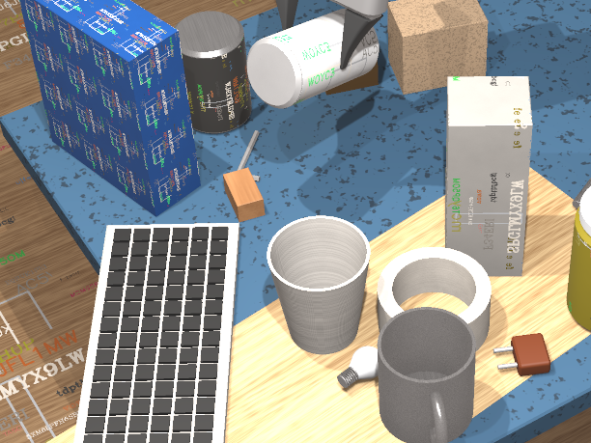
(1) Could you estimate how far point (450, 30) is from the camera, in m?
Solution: around 1.6 metres
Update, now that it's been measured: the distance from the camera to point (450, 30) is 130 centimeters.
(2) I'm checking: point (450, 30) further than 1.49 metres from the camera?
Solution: no
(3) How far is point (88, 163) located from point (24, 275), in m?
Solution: around 0.66 metres
